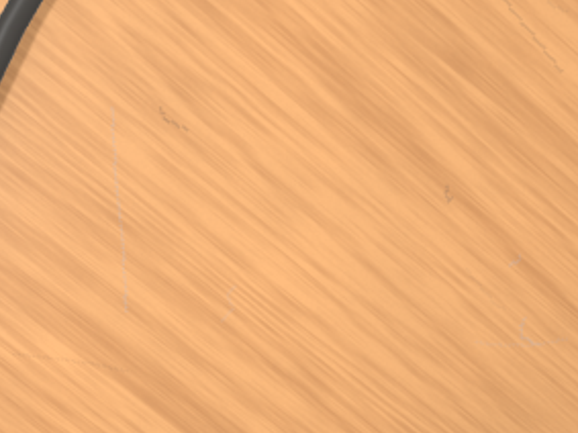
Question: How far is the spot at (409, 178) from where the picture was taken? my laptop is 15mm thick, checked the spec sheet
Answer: roughly 213mm

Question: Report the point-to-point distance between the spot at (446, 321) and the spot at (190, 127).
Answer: roughly 75mm

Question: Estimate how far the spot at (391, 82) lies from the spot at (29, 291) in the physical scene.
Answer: roughly 95mm

